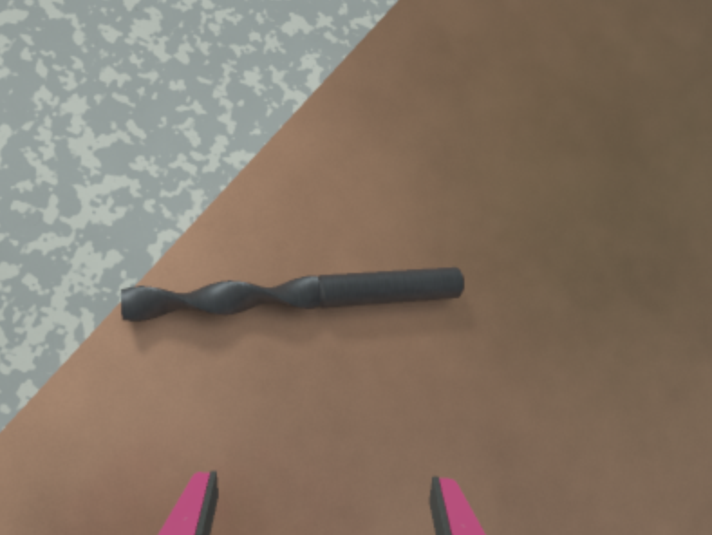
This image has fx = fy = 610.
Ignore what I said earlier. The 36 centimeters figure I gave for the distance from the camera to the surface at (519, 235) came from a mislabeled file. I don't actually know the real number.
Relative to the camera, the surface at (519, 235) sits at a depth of 23.9 centimeters.
